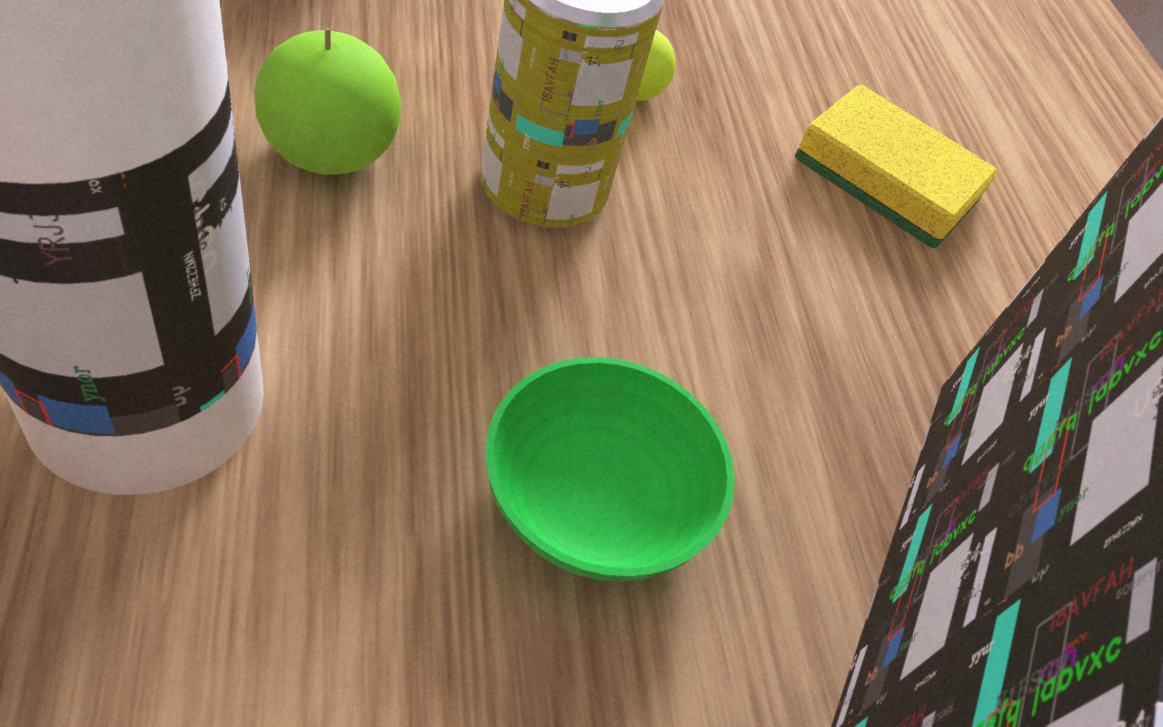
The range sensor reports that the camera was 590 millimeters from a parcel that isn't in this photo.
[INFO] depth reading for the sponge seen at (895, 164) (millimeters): 530
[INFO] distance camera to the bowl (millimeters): 404
